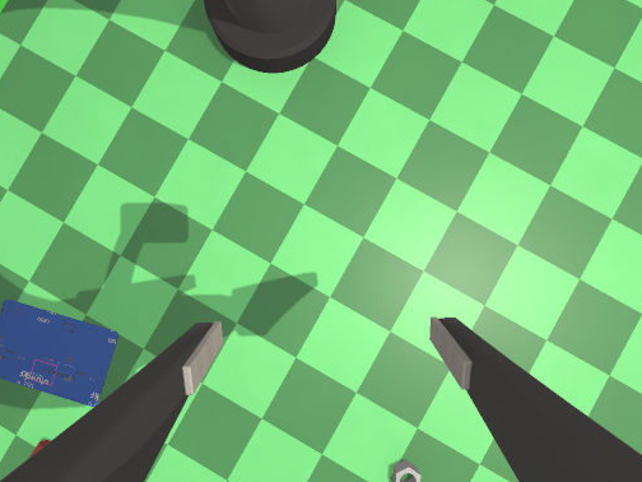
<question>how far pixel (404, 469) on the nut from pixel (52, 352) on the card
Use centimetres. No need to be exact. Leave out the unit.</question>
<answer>25</answer>
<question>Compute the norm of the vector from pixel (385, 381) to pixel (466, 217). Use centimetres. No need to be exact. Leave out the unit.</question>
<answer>13</answer>
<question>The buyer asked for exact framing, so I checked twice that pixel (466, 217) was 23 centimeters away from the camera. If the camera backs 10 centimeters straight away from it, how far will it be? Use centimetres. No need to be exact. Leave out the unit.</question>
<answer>33</answer>
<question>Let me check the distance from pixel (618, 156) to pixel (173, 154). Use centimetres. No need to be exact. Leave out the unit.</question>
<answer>32</answer>
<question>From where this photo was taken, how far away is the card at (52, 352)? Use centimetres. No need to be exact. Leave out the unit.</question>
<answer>23</answer>
